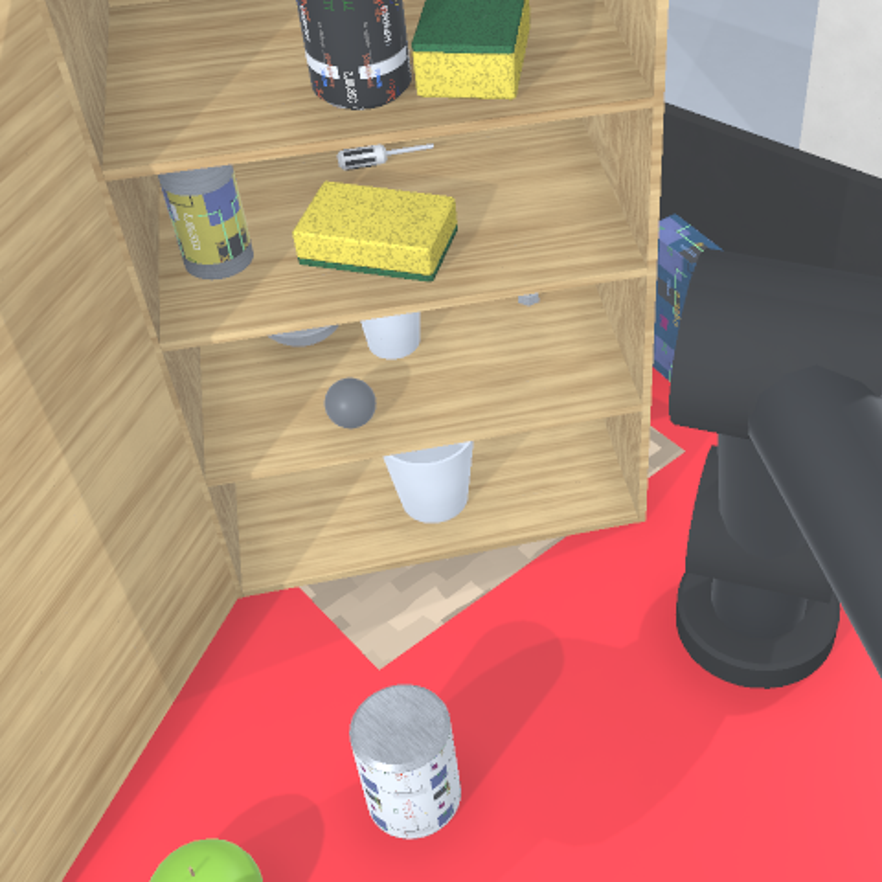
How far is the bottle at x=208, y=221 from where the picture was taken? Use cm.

93.3 cm

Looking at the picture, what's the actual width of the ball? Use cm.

4 cm

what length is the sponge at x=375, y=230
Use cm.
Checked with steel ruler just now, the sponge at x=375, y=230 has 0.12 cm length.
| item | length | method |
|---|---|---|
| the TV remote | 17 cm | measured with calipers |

Roughly 11.7 cm. The 0.12 cm figure must have the wrong number or unit.

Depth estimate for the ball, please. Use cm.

103.7 cm

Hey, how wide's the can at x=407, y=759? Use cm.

7 cm

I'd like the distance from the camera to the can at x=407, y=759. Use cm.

90.2 cm

